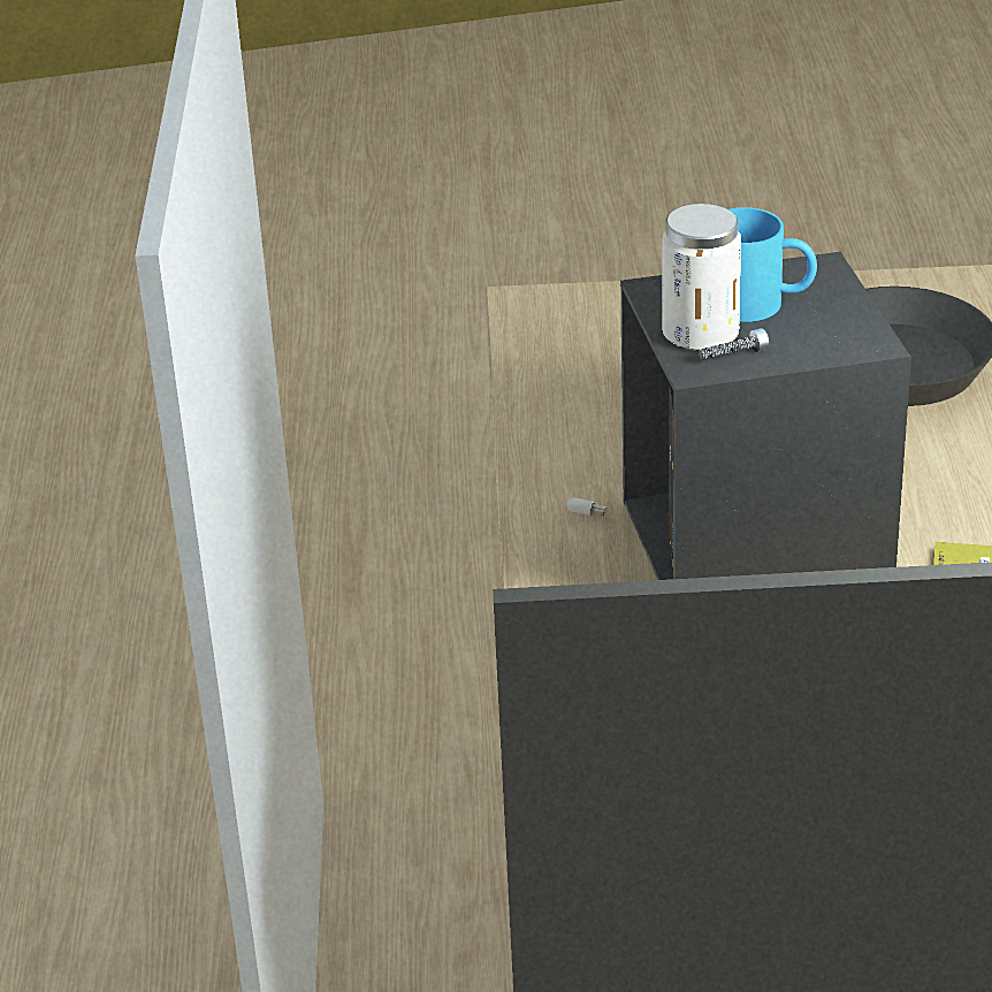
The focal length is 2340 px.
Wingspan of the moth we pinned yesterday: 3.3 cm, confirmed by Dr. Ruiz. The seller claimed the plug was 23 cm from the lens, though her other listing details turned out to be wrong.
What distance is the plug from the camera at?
~267 cm.
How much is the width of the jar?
~8 cm.
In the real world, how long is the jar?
~15 cm.
